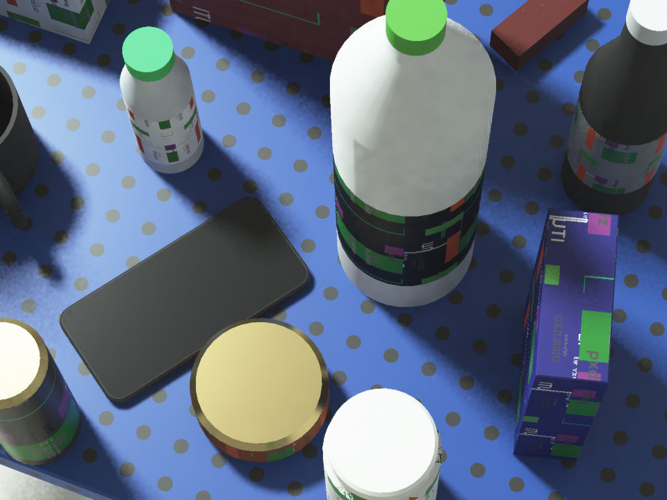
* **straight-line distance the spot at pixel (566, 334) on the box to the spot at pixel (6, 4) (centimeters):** 47.1
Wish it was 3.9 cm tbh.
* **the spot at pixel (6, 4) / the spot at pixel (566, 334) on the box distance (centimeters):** 47.1
